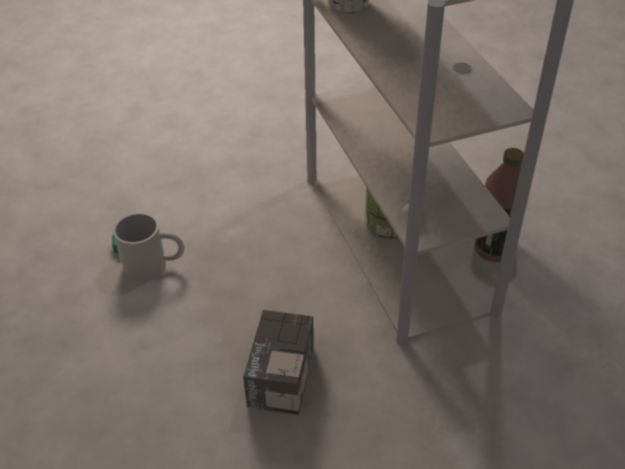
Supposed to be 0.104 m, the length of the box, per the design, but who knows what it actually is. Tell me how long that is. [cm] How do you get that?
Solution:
Depth ≈ 113.1 cm
Edges: (268, 409), (289, 314)
Size in pixels = √((289 − 268)² + (409 − 314)²) = 97 px
Focal length ≈ 810 px
True size = depth × size in pixels / focal length = 113.1 × 97 / 810 = 13.5 cm
